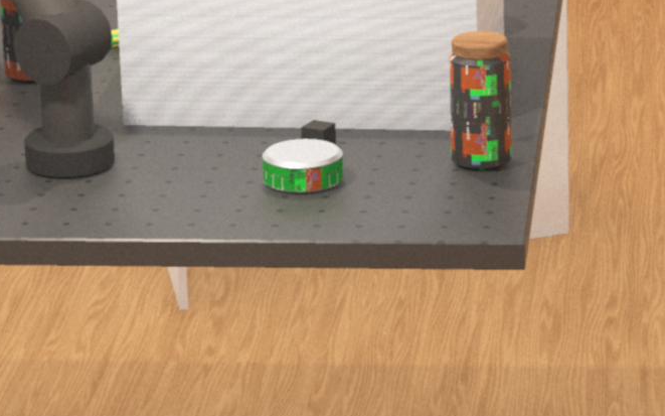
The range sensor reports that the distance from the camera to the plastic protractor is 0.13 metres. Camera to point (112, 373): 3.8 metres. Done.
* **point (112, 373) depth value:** 3.8 metres.
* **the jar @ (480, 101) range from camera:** 2.6 metres.
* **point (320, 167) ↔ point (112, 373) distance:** 1.3 metres.
